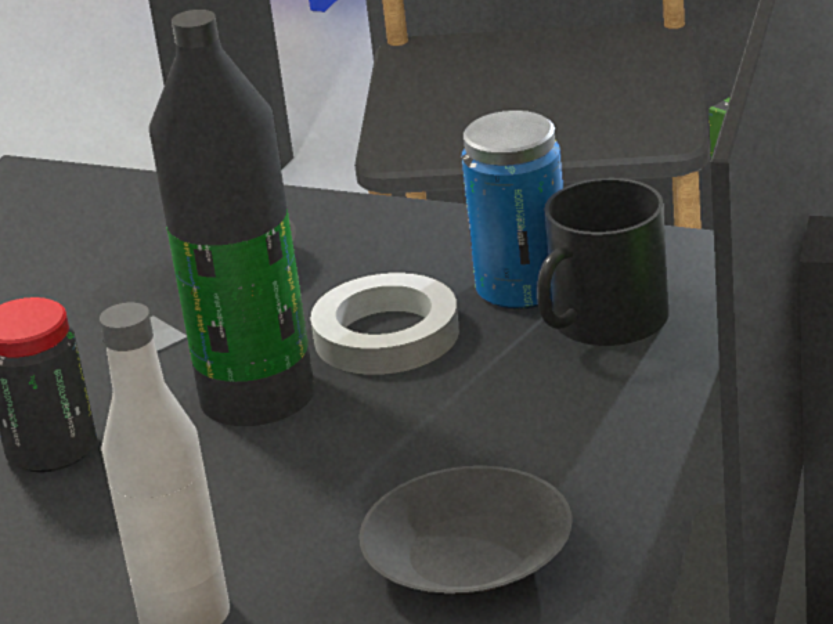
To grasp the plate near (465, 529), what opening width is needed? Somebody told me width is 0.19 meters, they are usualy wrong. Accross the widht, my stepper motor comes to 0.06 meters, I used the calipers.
0.14 meters.
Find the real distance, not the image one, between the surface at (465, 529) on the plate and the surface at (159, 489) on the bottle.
0.23 meters.
